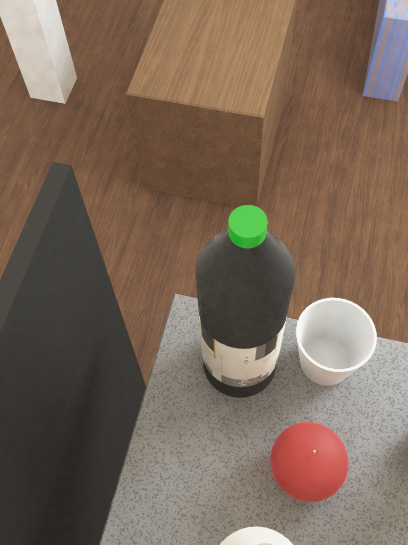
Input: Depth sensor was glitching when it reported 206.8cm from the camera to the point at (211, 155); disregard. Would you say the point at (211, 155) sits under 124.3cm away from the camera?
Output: nope
